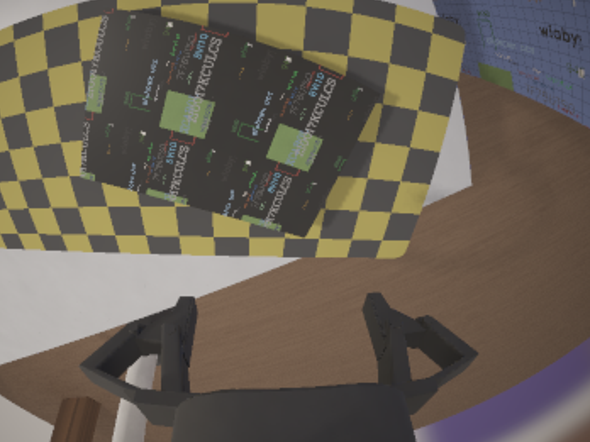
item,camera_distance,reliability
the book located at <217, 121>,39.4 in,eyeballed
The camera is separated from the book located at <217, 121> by 9.1 in.
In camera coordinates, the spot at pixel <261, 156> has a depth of 10 in.
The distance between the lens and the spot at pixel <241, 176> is 10.3 in.
